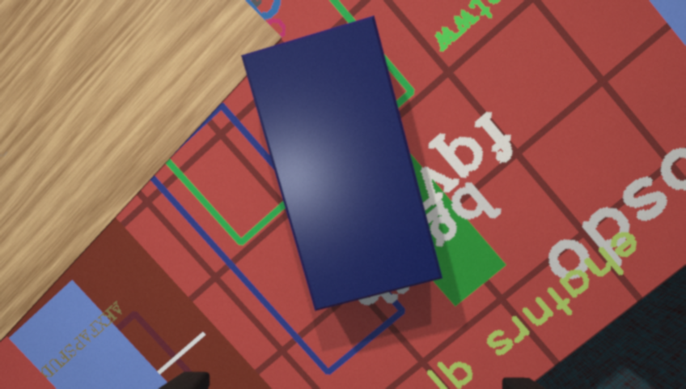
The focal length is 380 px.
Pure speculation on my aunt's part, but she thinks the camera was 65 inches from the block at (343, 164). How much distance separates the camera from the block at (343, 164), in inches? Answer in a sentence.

Measured from the camera, the block at (343, 164) is 4 inches away.

